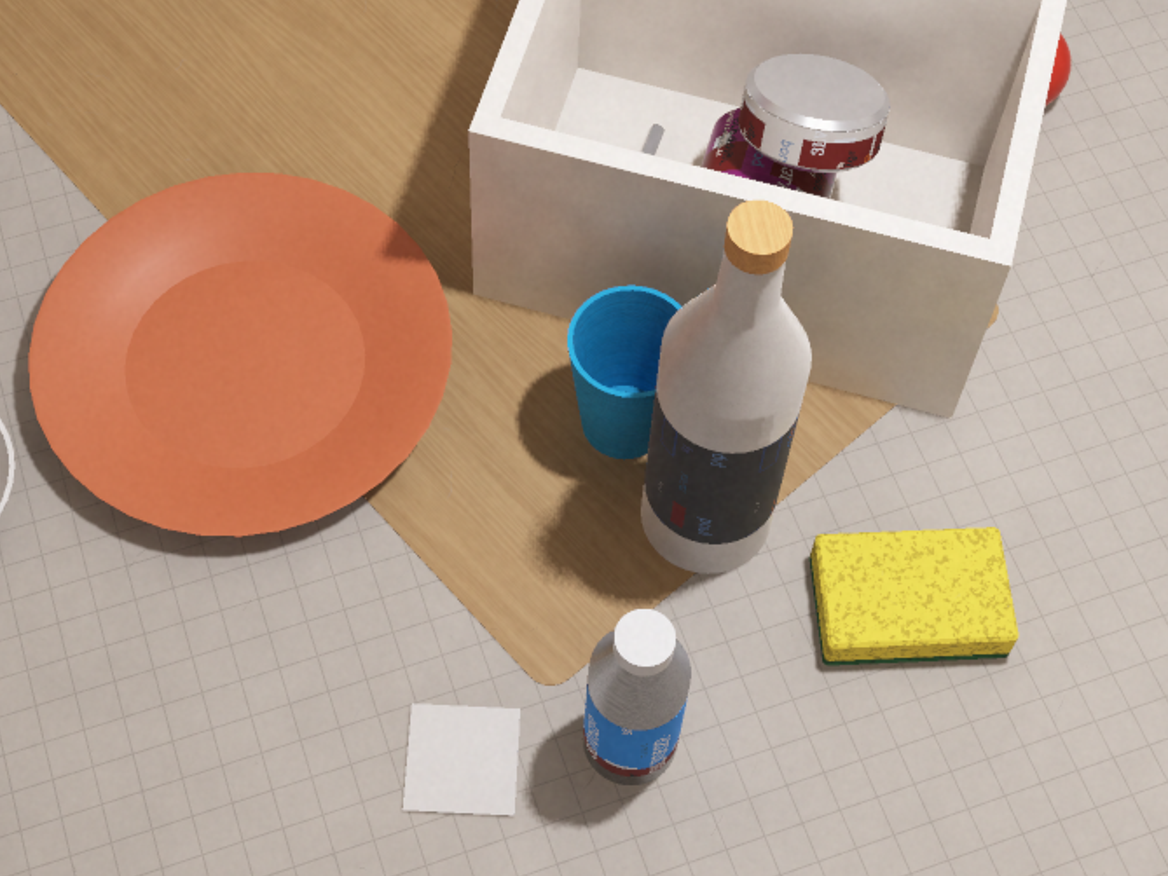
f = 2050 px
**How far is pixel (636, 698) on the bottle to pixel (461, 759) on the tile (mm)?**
144 millimeters

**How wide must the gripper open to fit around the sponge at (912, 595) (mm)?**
72 millimeters

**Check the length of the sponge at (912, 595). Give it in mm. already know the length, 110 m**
Roughly 108 millimeters. The 110 m figure must have the wrong number or unit.

